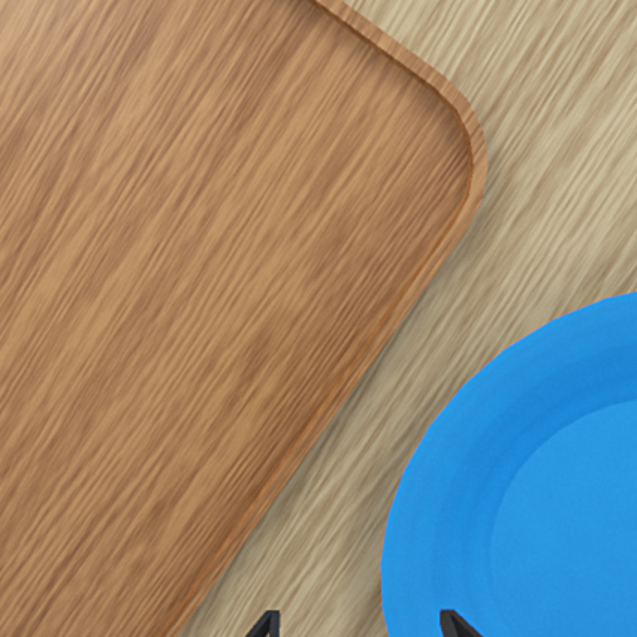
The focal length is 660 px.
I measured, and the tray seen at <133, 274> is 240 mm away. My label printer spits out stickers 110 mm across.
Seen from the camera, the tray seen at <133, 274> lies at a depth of 240 mm.
